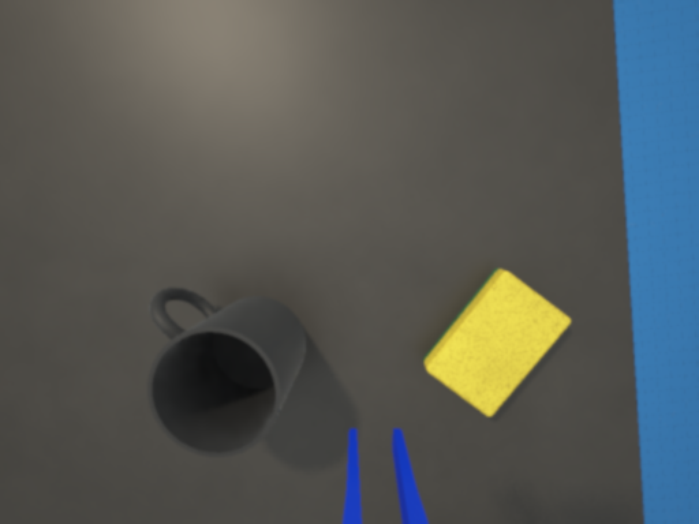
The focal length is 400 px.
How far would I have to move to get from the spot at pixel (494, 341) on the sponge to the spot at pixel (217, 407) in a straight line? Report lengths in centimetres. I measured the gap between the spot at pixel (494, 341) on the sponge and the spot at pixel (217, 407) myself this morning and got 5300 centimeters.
That 5300 centimeters doesn't fit this picture. I'd estimate 22 centimeters.

